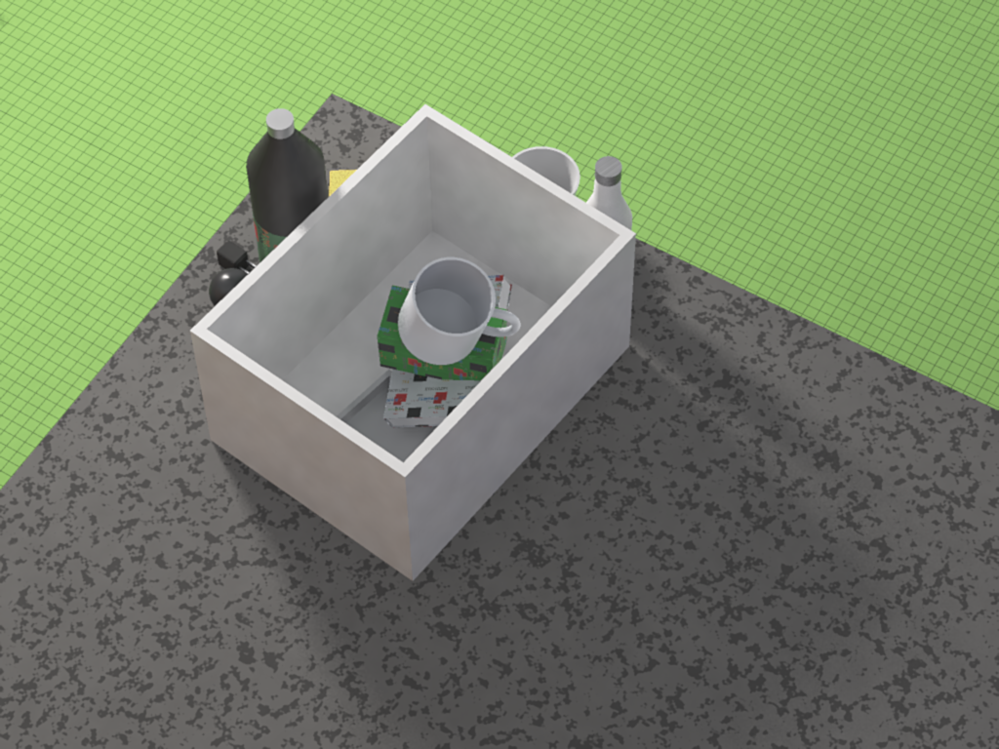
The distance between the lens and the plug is 307 centimeters.
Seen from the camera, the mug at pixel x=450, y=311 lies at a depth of 287 centimeters.
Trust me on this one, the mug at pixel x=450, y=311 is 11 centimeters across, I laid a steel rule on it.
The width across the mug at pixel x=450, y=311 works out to 11 centimeters.
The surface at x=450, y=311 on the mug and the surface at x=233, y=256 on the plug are 33 centimeters apart.
